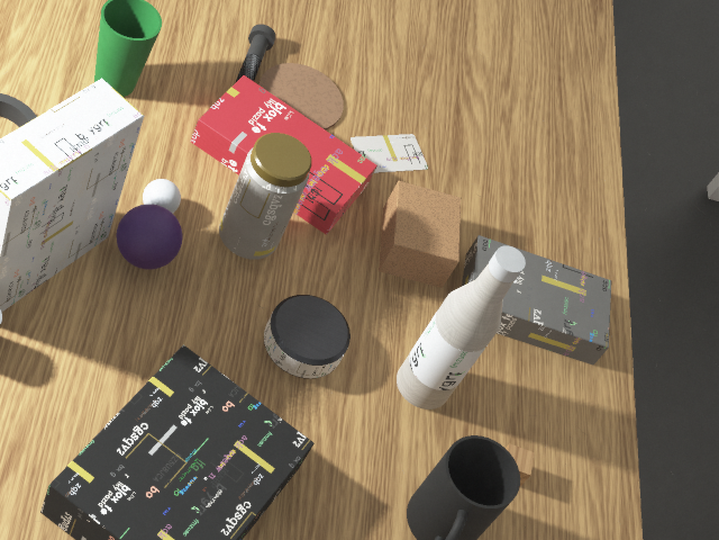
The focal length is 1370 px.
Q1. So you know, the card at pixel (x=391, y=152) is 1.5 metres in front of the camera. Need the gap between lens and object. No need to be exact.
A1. 1.5 metres

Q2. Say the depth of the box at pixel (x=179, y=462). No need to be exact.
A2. 1.1 metres

